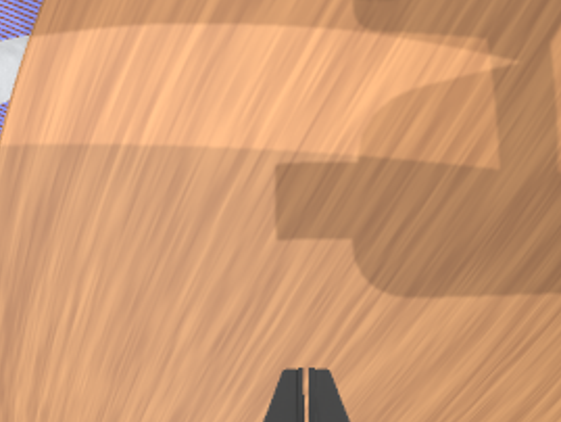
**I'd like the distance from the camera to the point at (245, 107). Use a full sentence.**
In camera coordinates, the point at (245, 107) has a depth of 0.13 meters.

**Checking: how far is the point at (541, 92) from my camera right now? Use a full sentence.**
The camera is separated from the point at (541, 92) by 0.124 meters.

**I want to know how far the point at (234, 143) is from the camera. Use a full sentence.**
The camera is separated from the point at (234, 143) by 0.134 meters.

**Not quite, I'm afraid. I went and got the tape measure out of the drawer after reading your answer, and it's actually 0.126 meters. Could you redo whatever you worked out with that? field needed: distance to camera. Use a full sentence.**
The distance from the camera to the point at (234, 143) is 0.126 meters.

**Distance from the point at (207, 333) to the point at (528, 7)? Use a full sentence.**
The 3D distance between the point at (528, 7) and the point at (207, 333) comes to 0.129 meters.

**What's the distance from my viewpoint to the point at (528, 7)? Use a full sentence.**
The camera is separated from the point at (528, 7) by 0.108 meters.

